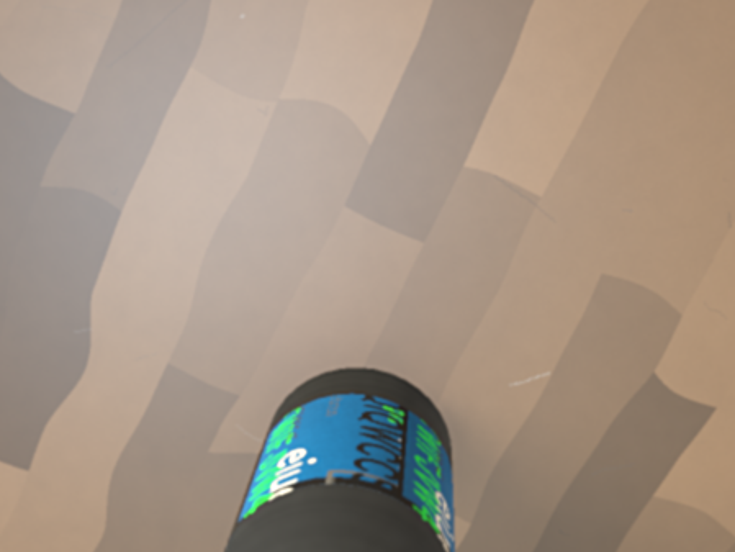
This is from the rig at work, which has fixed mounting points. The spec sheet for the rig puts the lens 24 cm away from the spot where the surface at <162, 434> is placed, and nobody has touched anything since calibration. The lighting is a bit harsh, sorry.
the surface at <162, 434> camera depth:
24 cm
